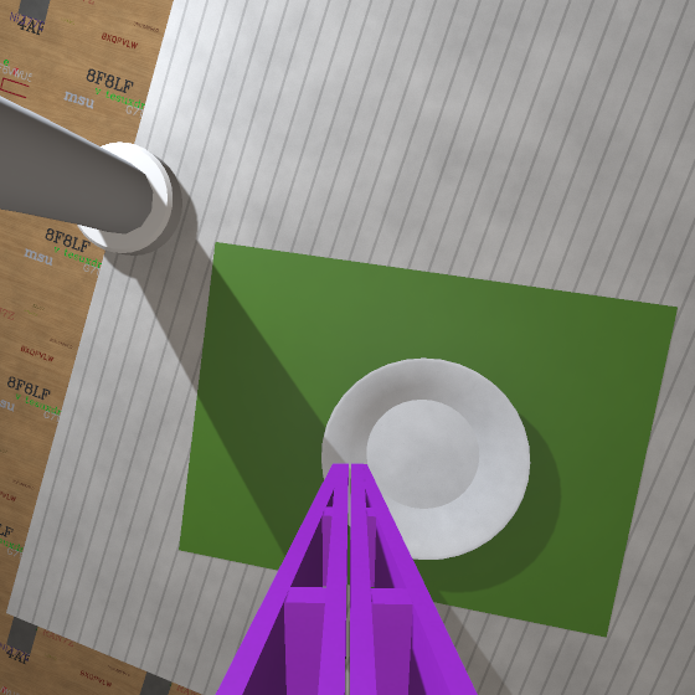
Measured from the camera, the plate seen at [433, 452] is 0.39m away.
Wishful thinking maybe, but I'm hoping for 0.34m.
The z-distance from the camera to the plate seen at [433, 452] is 0.39m.
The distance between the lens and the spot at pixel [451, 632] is 0.41m.
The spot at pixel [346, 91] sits 0.38m from the camera.
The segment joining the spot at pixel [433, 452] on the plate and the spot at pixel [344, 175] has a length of 0.24m.
